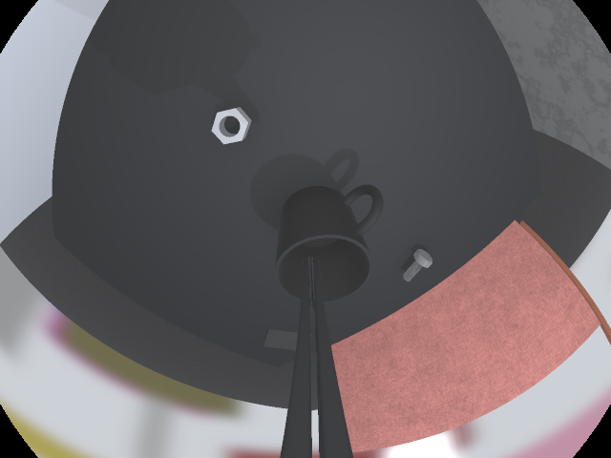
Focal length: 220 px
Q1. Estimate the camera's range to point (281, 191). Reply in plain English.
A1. 239 mm, roughly.

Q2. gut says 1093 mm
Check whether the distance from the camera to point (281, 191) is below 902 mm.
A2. Yes

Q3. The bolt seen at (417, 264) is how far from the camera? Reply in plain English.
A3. Looks like 290 mm.

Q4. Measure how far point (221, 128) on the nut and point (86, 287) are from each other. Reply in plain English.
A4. Straight line: 2556 mm.

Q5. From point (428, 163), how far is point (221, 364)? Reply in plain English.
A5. roughly 2786 mm

